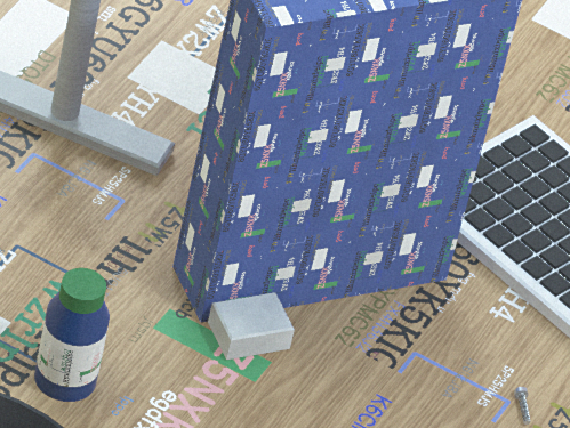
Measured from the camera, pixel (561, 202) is 3.51 m away.
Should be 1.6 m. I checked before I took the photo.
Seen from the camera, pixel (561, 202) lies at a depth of 1.6 m.
